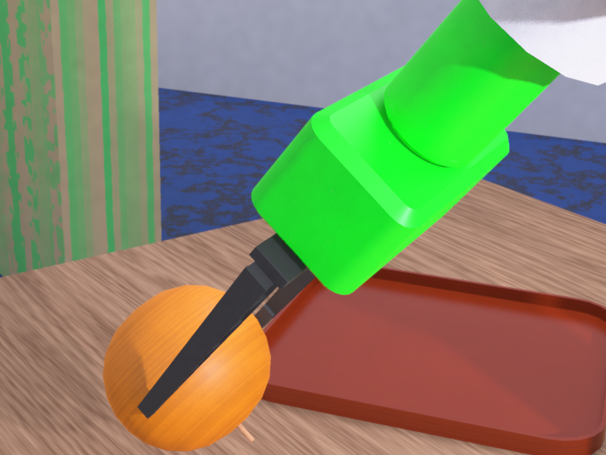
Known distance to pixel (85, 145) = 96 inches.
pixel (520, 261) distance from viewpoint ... 41.3 inches
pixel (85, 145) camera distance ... 96 inches
